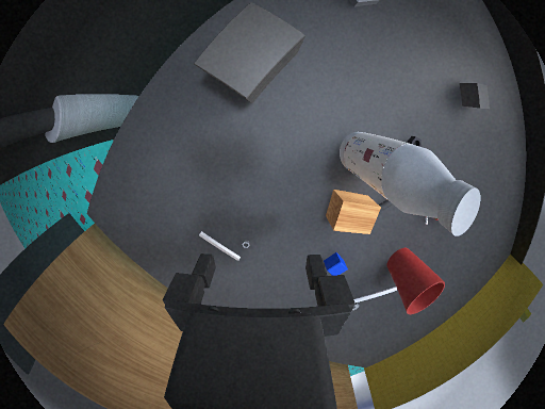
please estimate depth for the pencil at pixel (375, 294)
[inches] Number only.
12.8

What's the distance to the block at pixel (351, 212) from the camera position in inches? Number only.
8.1

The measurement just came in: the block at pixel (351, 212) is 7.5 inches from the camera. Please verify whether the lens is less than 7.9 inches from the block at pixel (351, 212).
yes

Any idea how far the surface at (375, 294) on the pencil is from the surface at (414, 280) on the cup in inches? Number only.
4.9

